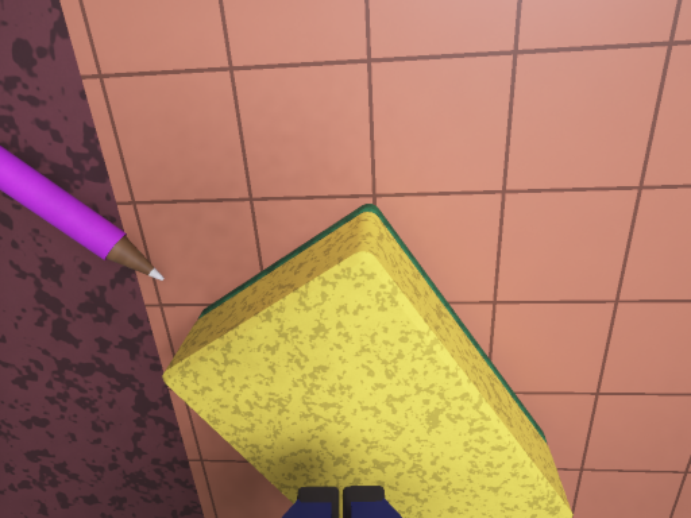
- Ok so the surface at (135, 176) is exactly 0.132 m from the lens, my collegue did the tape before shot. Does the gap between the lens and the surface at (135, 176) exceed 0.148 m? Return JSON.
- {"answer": false}
